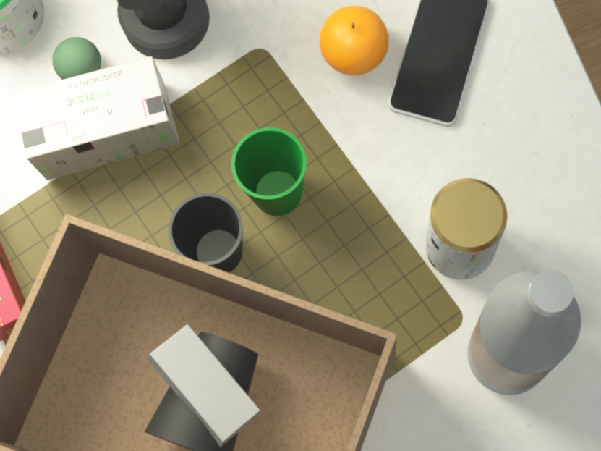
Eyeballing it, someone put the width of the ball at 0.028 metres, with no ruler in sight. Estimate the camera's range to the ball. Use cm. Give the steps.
True size ~ 4.3 cm
Endpoints: (53, 62), (98, 50)
Size in the image = sqrt((98 - 53)**2 + (62 - 50)**2) = 47 px
Focal length ~ 1240 px
Distance = focal length * true size / size in the image = 1240 * 4.3 / 47 = 113.4 cm
